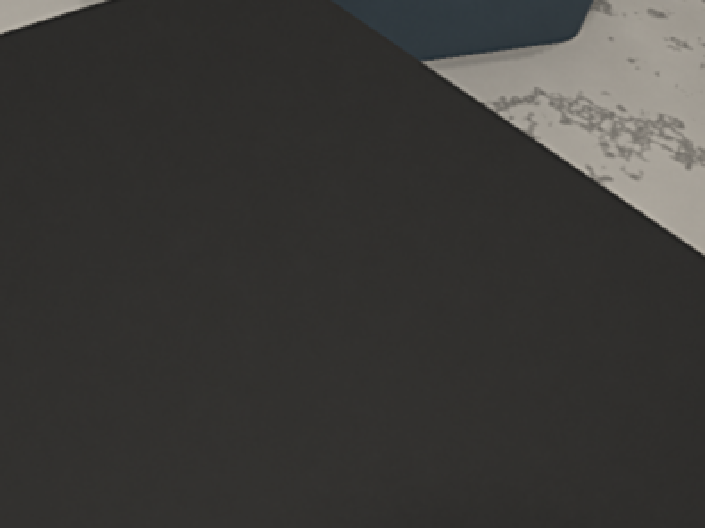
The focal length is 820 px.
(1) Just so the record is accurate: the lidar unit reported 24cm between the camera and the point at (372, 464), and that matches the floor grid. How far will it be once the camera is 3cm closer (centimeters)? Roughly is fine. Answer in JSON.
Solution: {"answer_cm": 21}
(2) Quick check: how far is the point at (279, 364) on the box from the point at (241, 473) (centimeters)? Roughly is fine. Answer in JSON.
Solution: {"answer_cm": 4}
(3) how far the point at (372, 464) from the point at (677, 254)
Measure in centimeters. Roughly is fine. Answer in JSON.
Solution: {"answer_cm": 17}
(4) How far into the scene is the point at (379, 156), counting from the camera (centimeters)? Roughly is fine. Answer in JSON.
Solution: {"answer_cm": 34}
